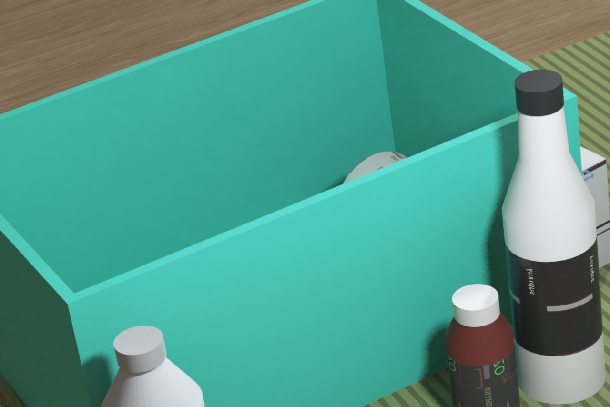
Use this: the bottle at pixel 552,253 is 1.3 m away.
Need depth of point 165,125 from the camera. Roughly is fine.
About 1.5 m
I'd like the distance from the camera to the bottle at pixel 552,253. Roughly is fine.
1.3 m
